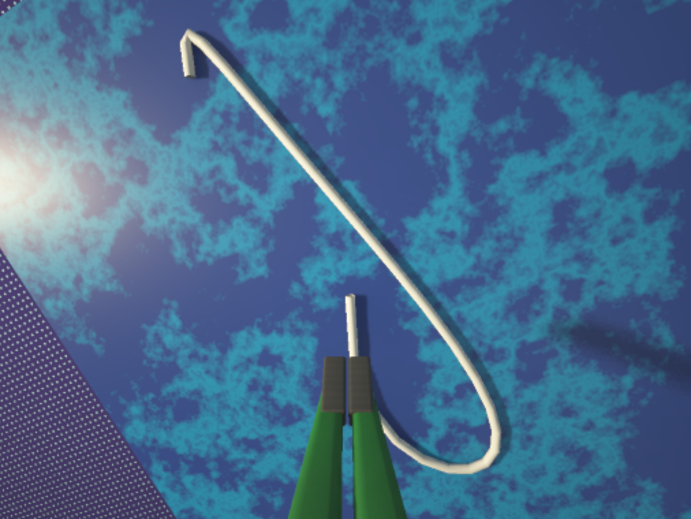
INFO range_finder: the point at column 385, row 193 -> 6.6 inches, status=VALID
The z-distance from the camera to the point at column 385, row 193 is 6.6 inches.
